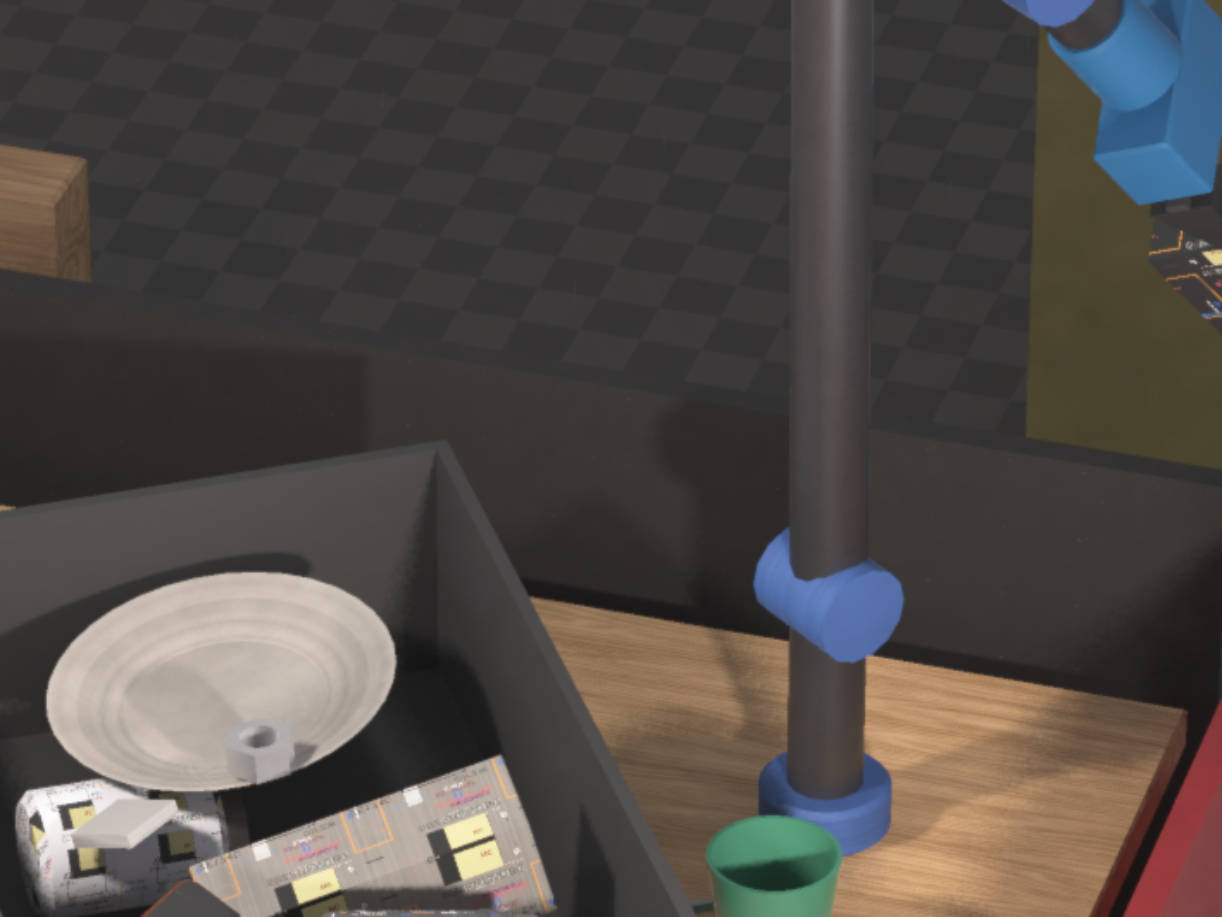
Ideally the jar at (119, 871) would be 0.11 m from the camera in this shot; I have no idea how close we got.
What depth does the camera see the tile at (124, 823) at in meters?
around 5.4 m
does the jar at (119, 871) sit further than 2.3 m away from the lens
yes
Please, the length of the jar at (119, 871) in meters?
around 0.14 m
